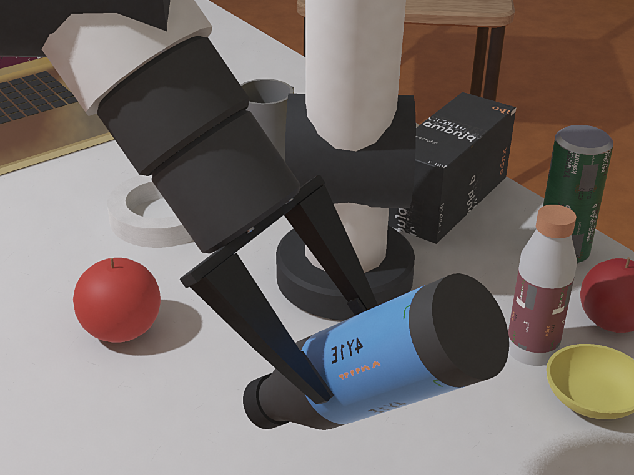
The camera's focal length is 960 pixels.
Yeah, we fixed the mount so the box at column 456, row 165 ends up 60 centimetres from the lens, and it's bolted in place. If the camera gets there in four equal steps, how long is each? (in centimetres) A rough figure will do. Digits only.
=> 15
